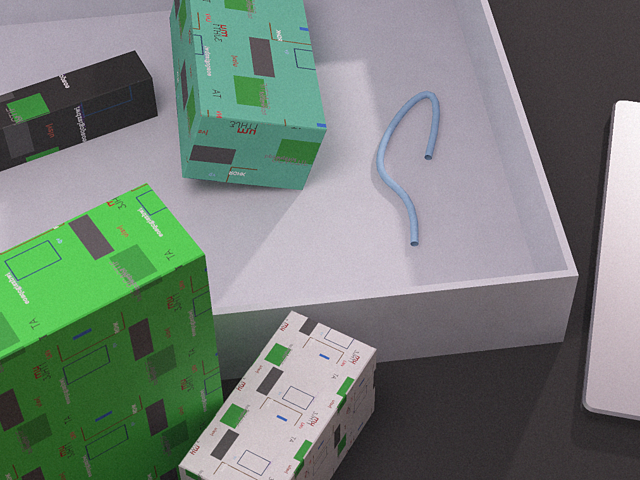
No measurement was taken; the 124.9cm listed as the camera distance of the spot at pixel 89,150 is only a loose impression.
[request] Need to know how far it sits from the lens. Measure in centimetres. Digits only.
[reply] 101.8
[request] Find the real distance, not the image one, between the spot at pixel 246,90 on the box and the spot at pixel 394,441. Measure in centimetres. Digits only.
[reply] 28.3
